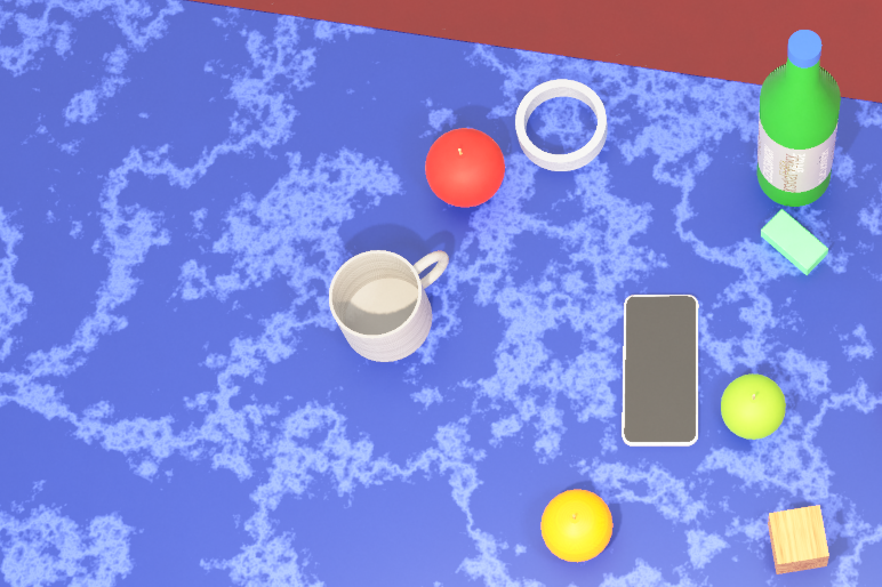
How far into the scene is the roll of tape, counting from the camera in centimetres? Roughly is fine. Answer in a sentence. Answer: I'd estimate 209cm.
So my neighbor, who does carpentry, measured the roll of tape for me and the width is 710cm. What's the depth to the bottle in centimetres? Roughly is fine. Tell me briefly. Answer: About 187cm.
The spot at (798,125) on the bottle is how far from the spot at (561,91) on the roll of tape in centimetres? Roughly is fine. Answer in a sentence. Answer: I'd say 32cm.
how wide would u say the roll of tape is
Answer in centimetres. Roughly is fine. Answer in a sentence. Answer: I think there's been a mix-up: it looks like 10cm, not 710cm.
